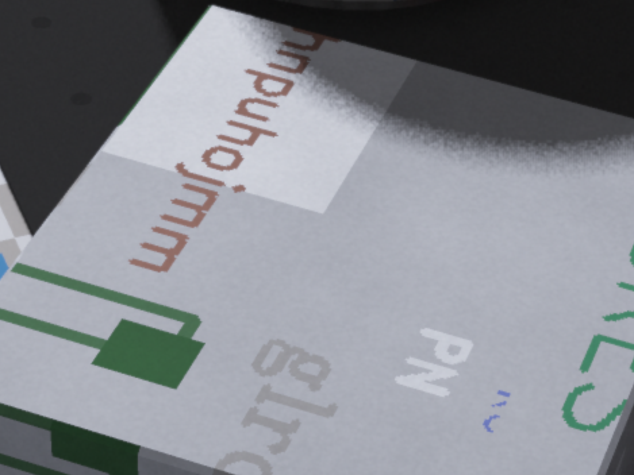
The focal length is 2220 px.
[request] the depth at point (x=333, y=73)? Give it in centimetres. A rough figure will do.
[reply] 31 cm
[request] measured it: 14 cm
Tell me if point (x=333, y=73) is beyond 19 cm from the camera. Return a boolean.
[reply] false
